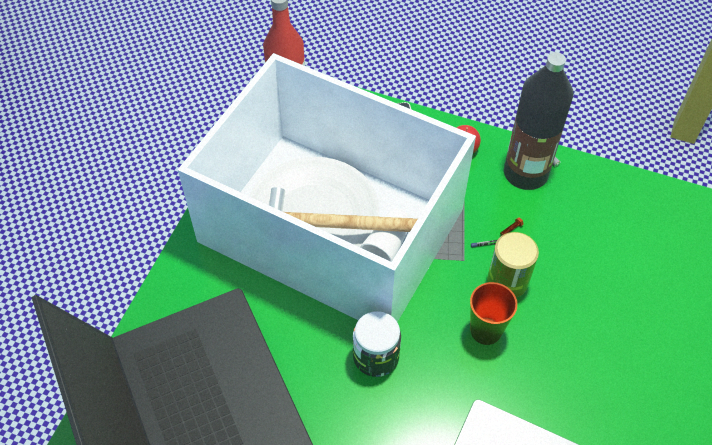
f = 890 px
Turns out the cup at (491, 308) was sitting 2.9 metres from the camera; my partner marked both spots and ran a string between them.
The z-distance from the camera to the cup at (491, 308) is 2.9 metres.
